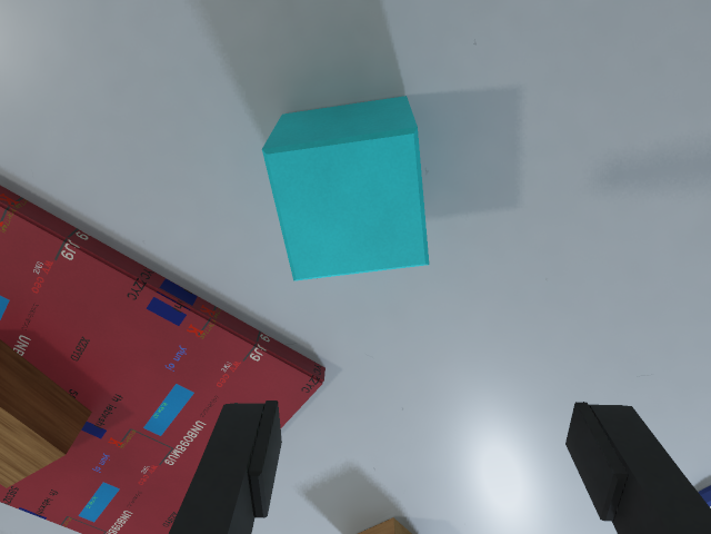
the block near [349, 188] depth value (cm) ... 13.9
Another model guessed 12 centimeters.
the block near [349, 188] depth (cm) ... 13.9
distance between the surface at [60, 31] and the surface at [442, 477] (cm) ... 24.7
